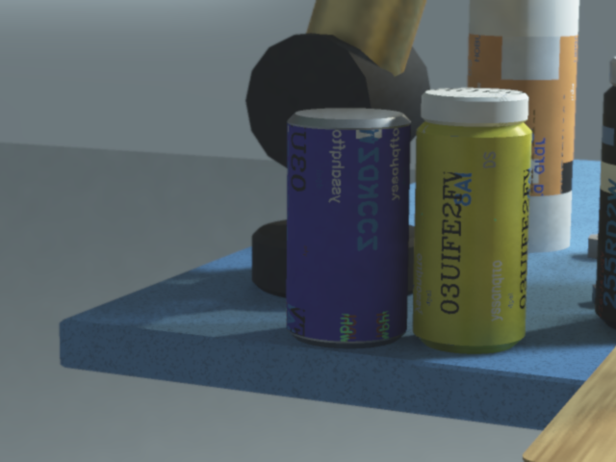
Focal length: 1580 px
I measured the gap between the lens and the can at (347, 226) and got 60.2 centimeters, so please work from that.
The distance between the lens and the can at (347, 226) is 60.2 centimeters.
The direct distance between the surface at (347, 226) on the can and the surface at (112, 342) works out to 11.7 centimeters.
